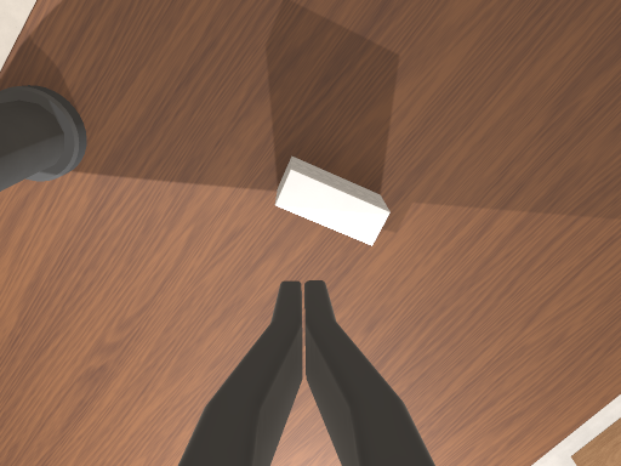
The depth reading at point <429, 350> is 552 mm.
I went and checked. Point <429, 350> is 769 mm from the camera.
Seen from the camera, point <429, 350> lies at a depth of 769 mm.
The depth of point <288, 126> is 629 mm.
